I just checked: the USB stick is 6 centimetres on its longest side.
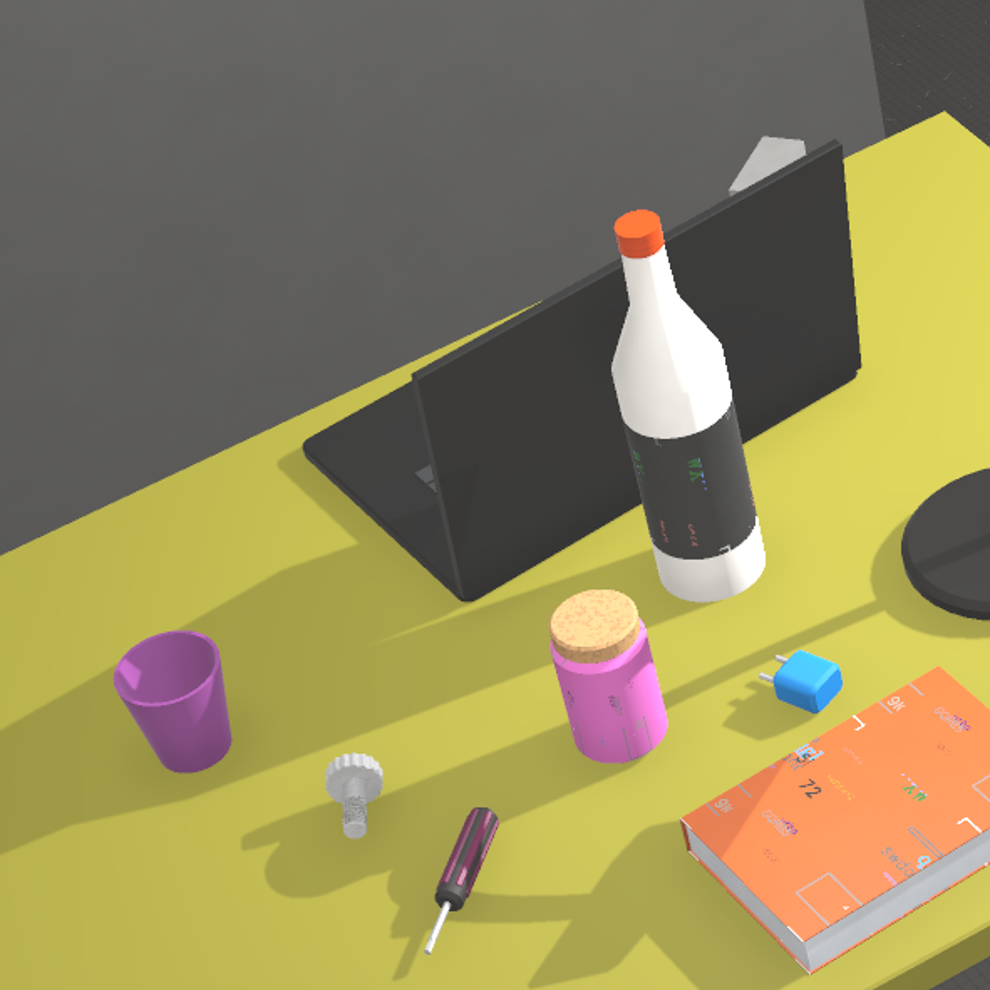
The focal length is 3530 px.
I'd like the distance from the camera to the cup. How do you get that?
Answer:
Real size ~ 9.6 cm
Opposite edges: (150, 636), (213, 762)
Size in the image = sqrt((213 - 150)**2 + (762 - 636)**2) = 141 px
Distance = focal length * real size / size in the image = 3530 * 9.6 / 141 = 240.3 cm
